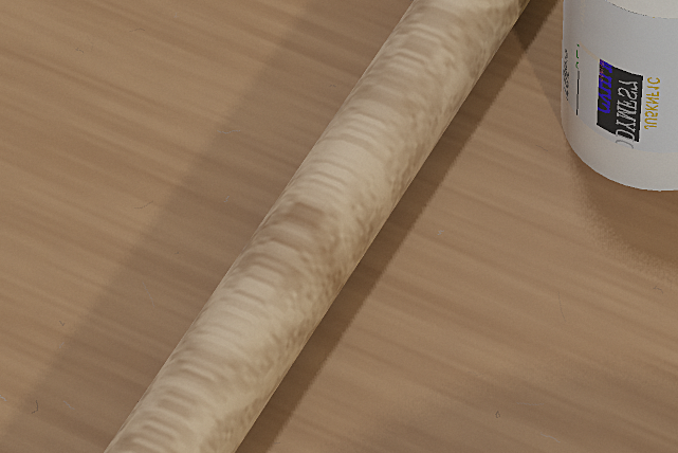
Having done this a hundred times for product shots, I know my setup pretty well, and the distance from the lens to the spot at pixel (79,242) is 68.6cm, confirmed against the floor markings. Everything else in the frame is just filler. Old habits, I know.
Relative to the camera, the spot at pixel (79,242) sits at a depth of 68.6cm.
